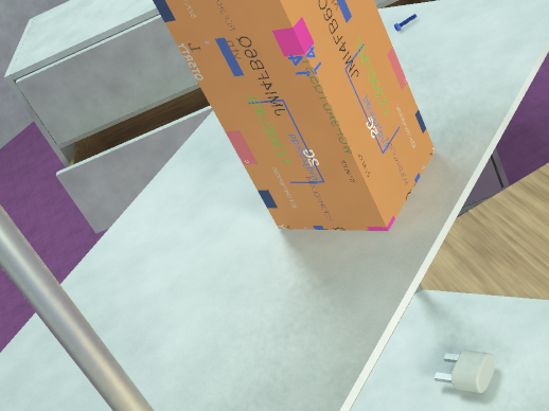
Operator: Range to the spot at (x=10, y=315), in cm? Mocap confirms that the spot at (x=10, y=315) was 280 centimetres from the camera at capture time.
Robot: The answer is 280 cm.
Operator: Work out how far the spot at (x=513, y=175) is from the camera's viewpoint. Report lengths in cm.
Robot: The camera is 228.9 cm from the spot at (x=513, y=175).
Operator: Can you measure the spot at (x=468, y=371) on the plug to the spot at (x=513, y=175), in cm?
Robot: It comes to 158.2 cm.
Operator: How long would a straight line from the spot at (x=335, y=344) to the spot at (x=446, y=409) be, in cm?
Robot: 39 cm
